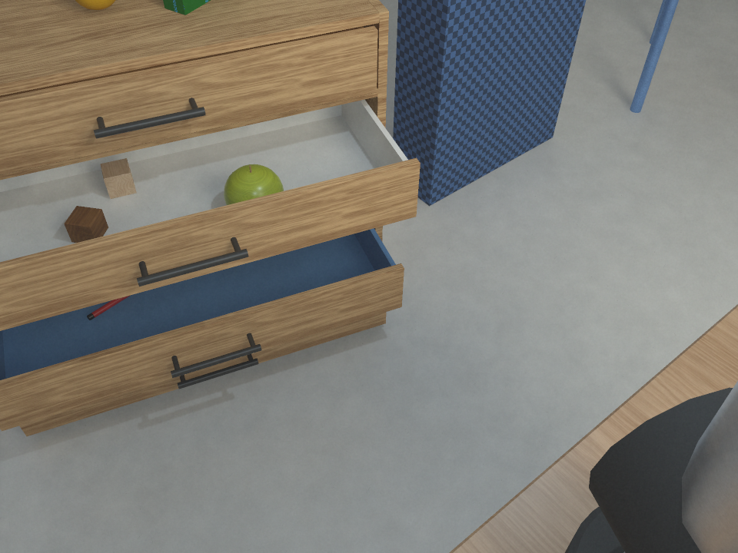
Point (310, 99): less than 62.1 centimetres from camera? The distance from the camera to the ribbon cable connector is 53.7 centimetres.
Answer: no
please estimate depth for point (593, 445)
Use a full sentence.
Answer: The depth of point (593, 445) is 48 centimetres.
